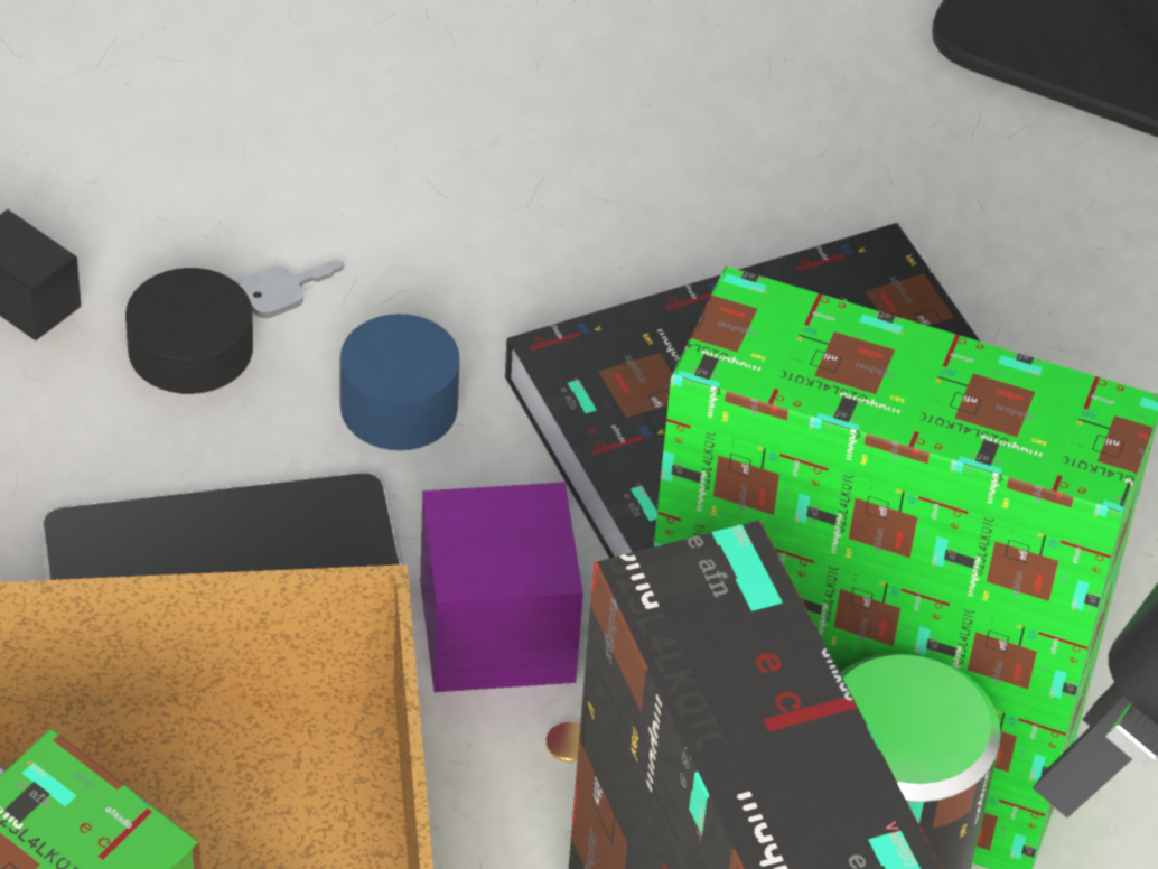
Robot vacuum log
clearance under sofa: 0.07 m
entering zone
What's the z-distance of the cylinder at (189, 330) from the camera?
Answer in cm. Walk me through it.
Actual span ≈ 5.4 cm
Opposite edges: (127, 330), (252, 330)
Span in pixels = 252 - 127 = 125 px
Focal length ≈ 3580 px
Depth = focal length * actual span / span in pixels = 3580 * 5.4 / 125 = 154.7 cm
